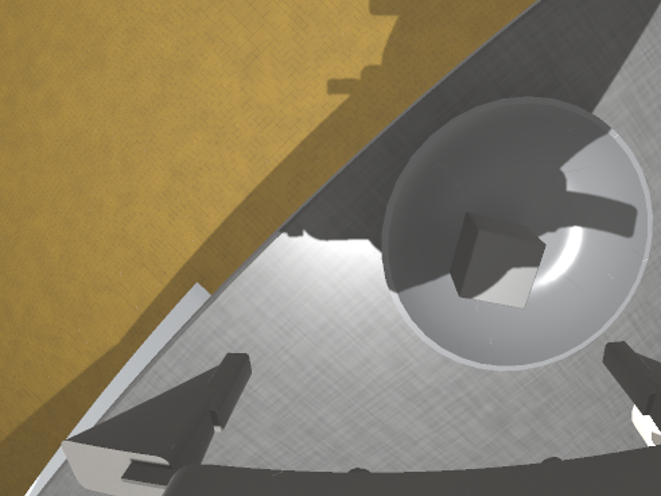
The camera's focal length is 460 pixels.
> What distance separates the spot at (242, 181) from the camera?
~109.8 cm
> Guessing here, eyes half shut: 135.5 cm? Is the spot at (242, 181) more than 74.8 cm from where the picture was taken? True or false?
true
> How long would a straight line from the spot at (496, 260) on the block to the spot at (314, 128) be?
~90.1 cm
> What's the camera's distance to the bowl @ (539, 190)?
~21.4 cm
